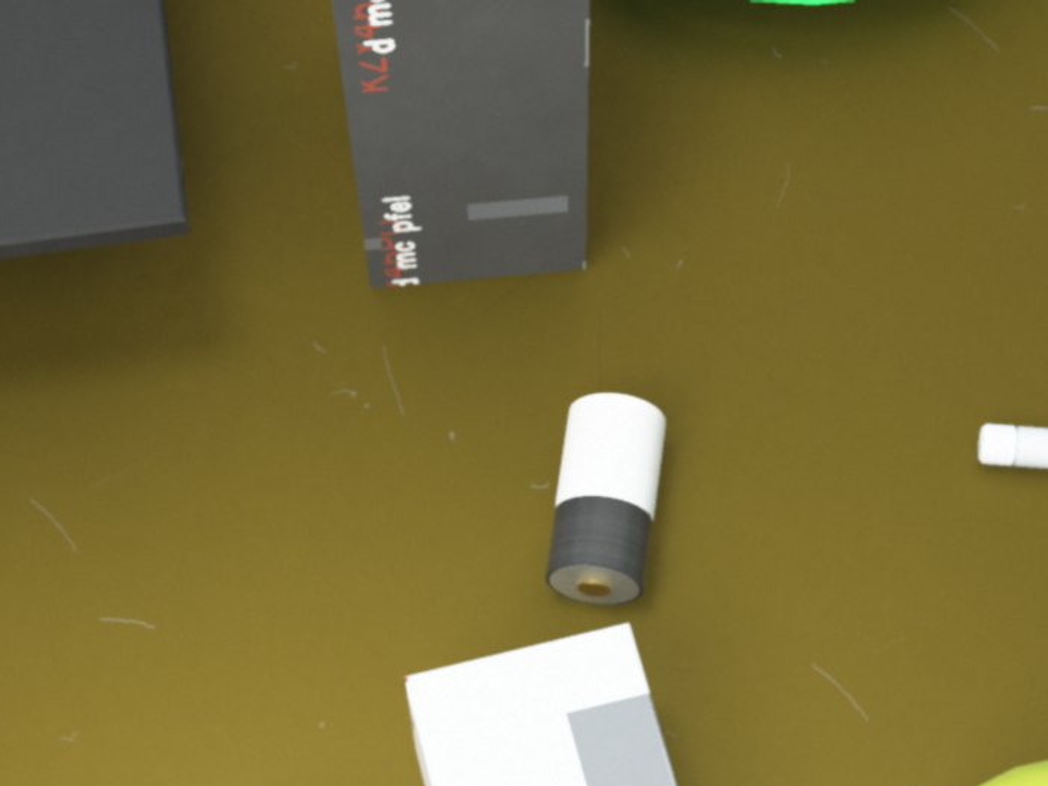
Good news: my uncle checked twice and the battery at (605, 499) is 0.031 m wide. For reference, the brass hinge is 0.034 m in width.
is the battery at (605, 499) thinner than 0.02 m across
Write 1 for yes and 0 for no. 0
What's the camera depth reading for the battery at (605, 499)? The camera is 0.81 m from the battery at (605, 499).
